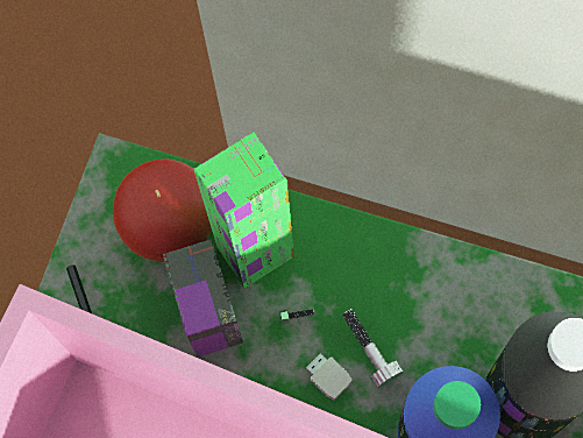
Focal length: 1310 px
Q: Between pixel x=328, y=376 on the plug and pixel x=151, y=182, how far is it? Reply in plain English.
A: Measured in 3D, the distance from pixel x=328, y=376 on the plug to pixel x=151, y=182 is 7.7 inches.
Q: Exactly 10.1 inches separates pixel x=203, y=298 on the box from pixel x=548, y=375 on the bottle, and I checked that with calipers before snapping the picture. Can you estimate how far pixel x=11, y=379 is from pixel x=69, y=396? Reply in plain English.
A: Measured in 3D, the distance from pixel x=69, y=396 to pixel x=11, y=379 is 5.3 inches.
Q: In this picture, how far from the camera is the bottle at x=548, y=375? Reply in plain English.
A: In camera coordinates, the bottle at x=548, y=375 has a depth of 31.7 inches.
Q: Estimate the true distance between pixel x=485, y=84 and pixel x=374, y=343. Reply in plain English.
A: Pixel x=485, y=84 and pixel x=374, y=343 are 14.8 inches apart.
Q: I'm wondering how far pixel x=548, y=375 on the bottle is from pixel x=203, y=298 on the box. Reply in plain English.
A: From pixel x=203, y=298 on the box to pixel x=548, y=375 on the bottle it is 10.1 inches.
